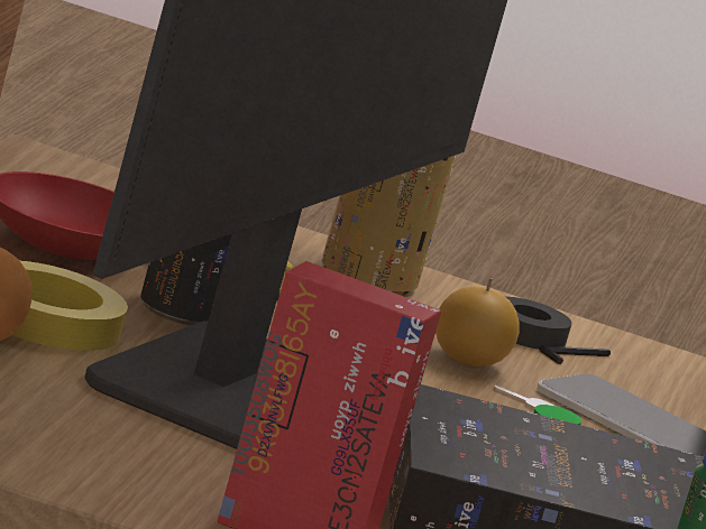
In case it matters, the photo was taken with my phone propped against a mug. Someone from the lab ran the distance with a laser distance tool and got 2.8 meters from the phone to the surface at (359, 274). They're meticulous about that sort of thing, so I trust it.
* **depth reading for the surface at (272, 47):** 2.37 meters
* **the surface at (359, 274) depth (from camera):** 2.8 meters
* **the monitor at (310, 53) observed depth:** 2.42 meters
